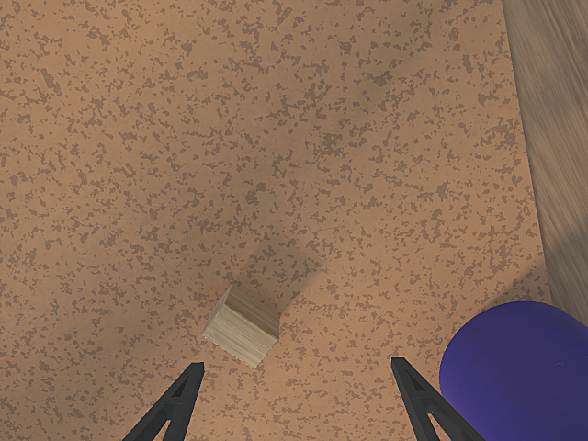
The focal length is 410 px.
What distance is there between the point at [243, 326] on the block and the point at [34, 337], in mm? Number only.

125

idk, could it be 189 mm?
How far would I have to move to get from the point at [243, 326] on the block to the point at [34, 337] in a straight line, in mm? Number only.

125

